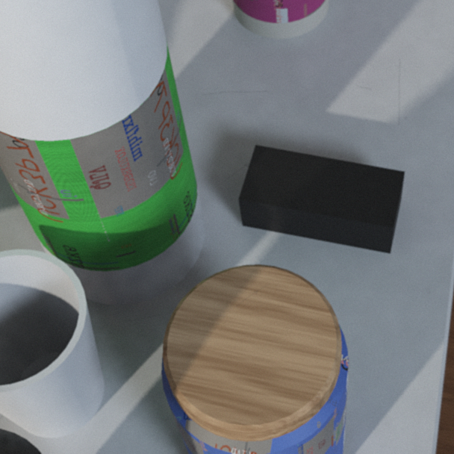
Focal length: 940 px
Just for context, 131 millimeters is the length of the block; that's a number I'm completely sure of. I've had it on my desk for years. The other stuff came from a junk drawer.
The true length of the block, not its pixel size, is 131 millimeters.
